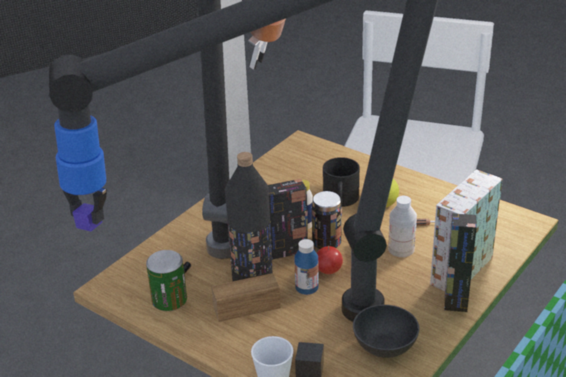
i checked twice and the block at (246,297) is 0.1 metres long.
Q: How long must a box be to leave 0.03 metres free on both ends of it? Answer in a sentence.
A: That would be 0.16 metres.
